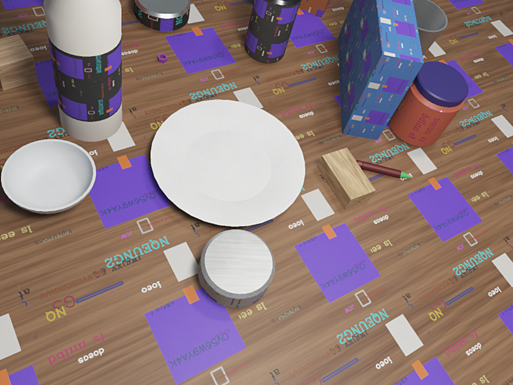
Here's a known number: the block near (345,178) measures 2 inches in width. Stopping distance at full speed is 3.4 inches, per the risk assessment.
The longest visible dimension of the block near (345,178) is 3 inches.
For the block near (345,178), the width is 2 inches.
